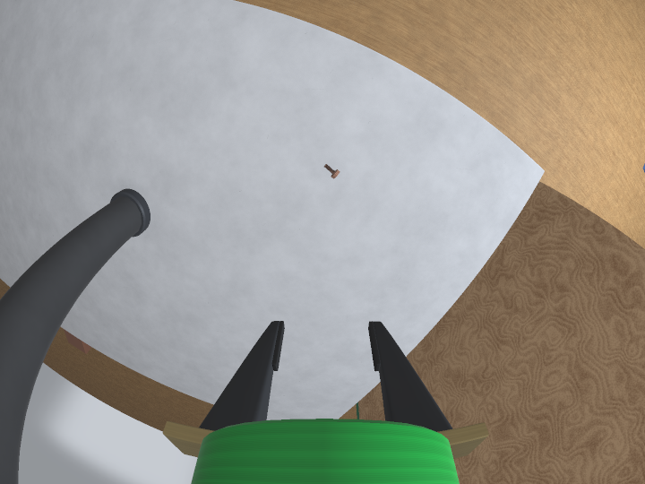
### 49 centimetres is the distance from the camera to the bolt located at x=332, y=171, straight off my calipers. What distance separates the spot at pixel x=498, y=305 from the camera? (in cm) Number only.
71.9

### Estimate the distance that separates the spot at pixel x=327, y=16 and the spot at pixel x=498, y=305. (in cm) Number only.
155.3

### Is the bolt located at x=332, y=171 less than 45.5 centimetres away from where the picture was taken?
No.

